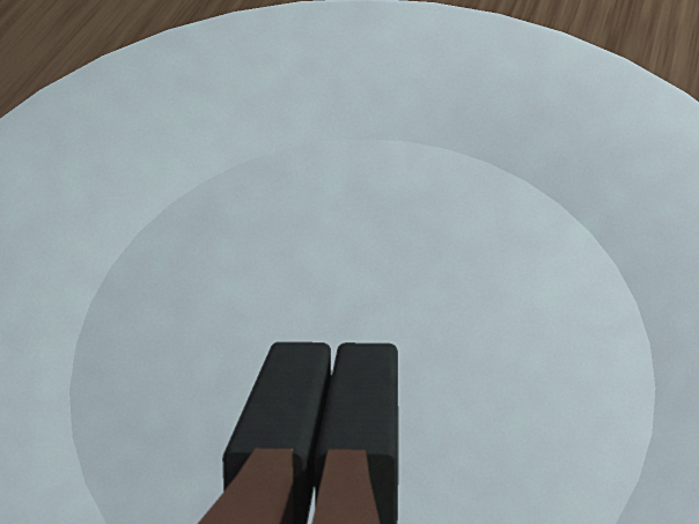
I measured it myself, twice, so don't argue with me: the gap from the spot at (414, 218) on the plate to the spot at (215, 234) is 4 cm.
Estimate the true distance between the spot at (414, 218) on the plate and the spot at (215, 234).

4 cm

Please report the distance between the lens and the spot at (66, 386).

15 cm

